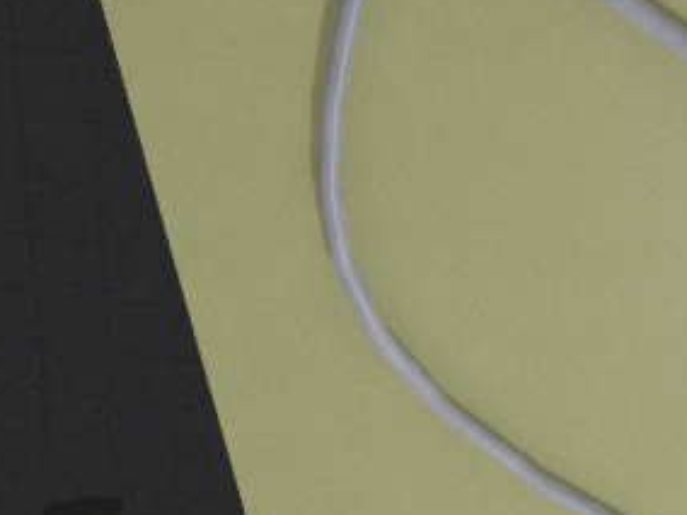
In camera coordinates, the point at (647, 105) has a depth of 24 centimetres.
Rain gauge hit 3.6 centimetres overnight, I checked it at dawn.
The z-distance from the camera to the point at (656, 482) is 30.2 centimetres.
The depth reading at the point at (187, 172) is 26.4 centimetres.
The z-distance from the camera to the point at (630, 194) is 25.3 centimetres.
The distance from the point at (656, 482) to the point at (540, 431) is 3.4 centimetres.
